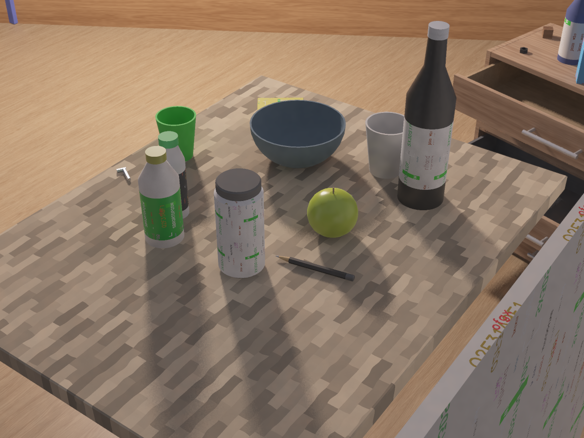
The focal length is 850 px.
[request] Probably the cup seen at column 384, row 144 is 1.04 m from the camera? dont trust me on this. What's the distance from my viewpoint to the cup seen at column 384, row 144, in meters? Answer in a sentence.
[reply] The depth is 1.4 m.
